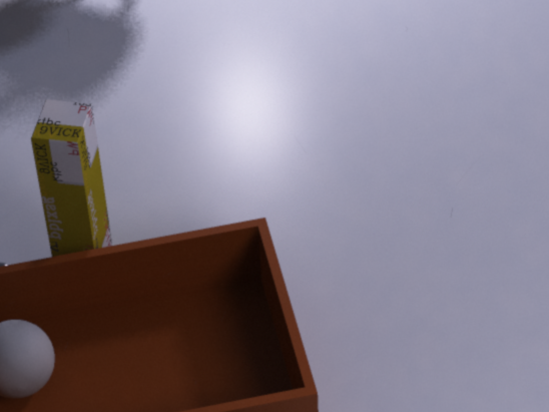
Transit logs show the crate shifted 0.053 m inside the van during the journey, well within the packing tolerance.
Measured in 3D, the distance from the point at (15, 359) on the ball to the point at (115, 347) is 0.1 m.
